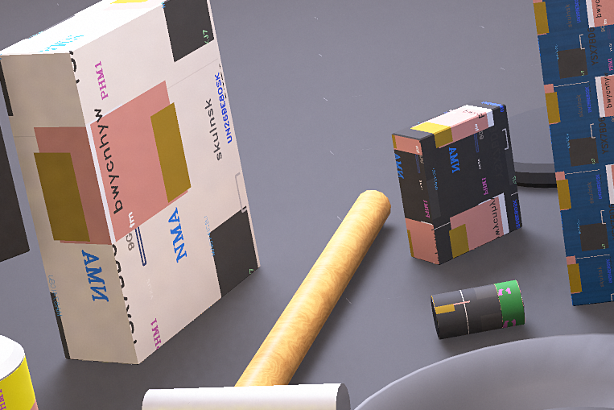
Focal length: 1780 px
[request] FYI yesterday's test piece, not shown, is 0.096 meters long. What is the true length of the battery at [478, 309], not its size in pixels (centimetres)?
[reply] 5.2 centimetres.
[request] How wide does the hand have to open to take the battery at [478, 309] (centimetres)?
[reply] 2.5 centimetres.
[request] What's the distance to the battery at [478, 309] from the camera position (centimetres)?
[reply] 101.3 centimetres.
